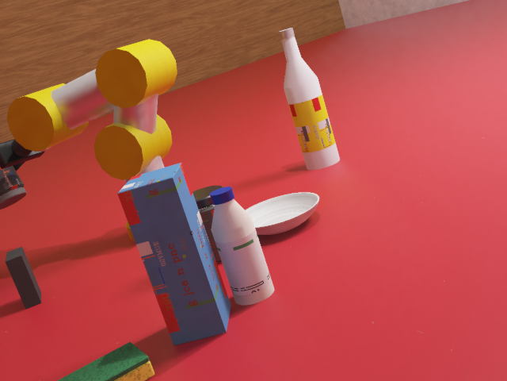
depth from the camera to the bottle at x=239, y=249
821 mm
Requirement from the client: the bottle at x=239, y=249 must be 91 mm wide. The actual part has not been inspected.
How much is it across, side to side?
53 mm
